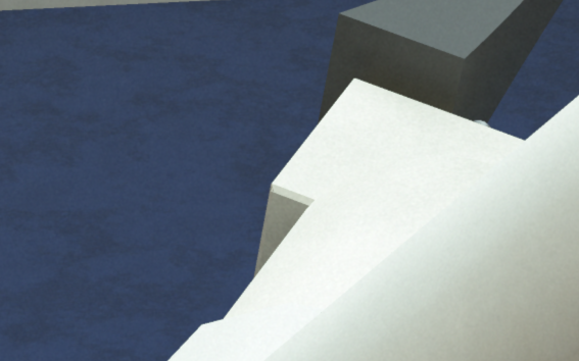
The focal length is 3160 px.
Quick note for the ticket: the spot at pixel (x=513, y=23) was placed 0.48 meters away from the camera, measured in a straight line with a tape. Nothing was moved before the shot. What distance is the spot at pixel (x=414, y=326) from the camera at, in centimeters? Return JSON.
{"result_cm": 29.1}
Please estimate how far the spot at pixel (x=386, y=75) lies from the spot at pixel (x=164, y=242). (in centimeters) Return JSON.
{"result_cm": 163.4}
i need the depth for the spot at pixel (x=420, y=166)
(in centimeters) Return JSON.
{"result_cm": 41.5}
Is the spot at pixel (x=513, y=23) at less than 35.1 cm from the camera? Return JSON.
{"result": false}
